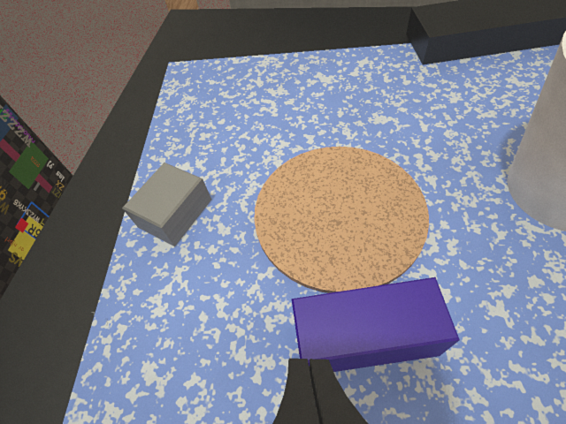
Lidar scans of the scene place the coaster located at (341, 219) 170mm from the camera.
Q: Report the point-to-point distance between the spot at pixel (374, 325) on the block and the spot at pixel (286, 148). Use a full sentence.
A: The 3D distance between the spot at pixel (374, 325) on the block and the spot at pixel (286, 148) comes to 113mm.
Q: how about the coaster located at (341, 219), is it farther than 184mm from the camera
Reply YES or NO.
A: NO
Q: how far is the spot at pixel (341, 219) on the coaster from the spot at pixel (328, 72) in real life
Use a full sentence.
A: The spot at pixel (341, 219) on the coaster and the spot at pixel (328, 72) are 115mm apart.
